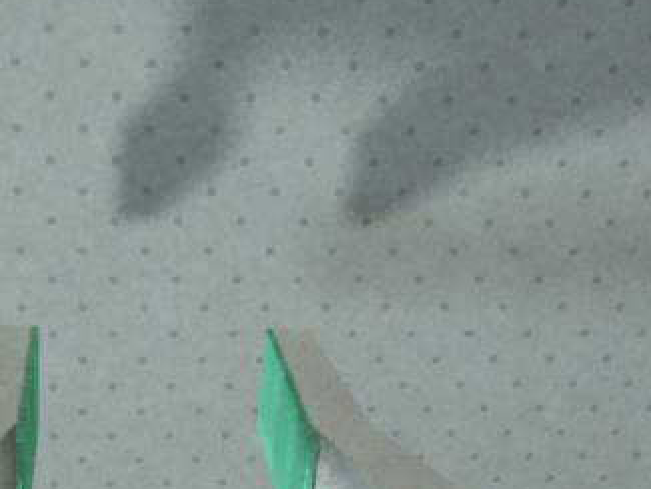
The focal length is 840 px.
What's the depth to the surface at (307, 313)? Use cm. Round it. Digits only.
19
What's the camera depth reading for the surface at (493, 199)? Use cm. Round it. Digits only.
19
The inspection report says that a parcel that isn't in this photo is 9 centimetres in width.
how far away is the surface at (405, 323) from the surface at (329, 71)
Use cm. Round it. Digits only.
6
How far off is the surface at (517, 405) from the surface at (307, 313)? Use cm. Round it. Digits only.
6
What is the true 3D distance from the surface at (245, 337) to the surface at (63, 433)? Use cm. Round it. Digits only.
5
